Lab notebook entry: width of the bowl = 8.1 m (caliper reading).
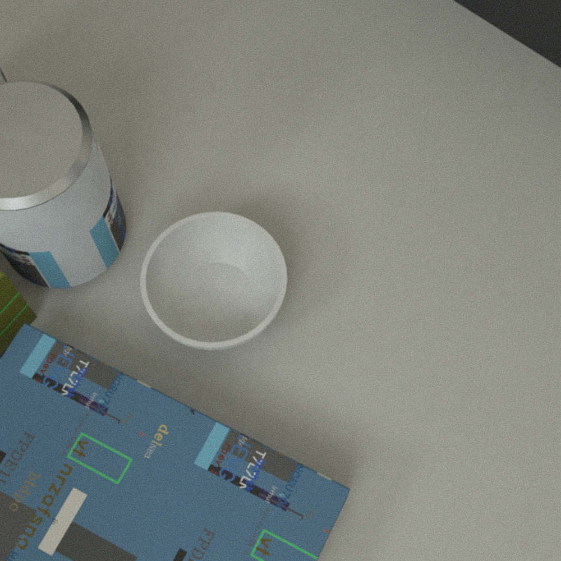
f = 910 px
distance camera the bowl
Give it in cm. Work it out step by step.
8.1 m can't be right, so I'll go by the picture.
Actual size ≈ 8.1 cm
Edge pixels: (163, 331), (264, 230)
Size in the image = √((264 - 163)² + (331 - 230)²) = 143 px
Distance = focal length × actual size / size in the image = 910 × 8.1 / 143 = 51.5 cm
